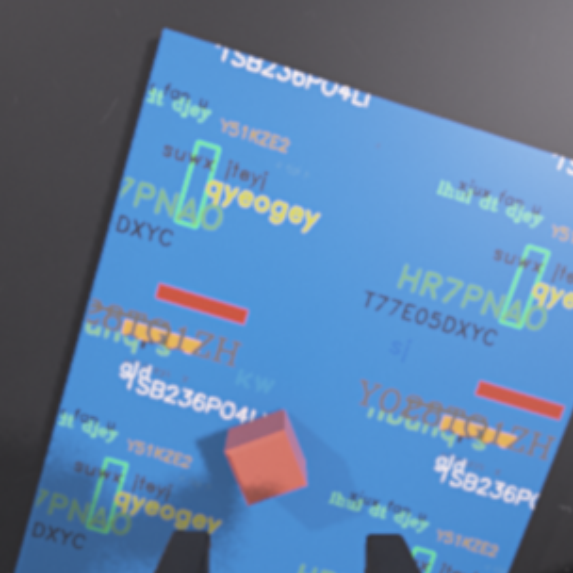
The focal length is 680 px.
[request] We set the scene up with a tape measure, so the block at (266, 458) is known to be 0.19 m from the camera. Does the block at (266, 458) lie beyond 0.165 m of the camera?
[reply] yes
